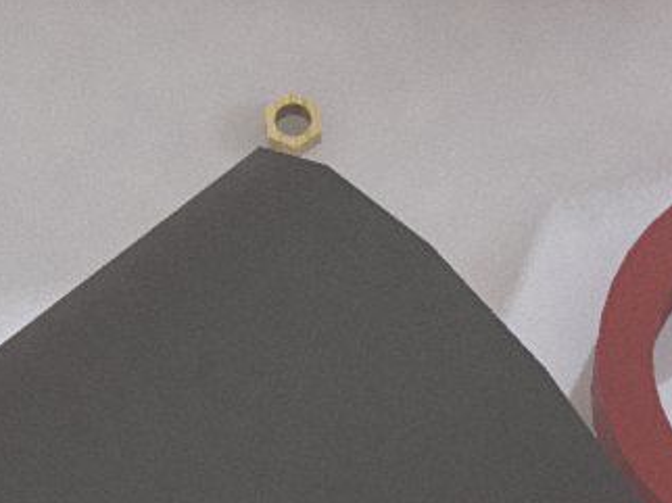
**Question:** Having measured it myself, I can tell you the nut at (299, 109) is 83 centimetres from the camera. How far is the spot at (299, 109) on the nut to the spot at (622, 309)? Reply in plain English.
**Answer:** Straight line: 8 centimetres.

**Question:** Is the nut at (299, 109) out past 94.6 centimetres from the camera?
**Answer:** Nope.

